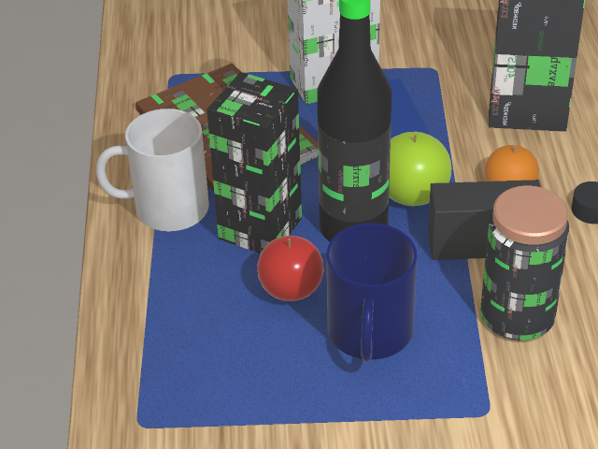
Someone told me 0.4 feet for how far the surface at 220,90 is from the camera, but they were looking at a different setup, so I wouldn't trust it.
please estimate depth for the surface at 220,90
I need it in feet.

5.3

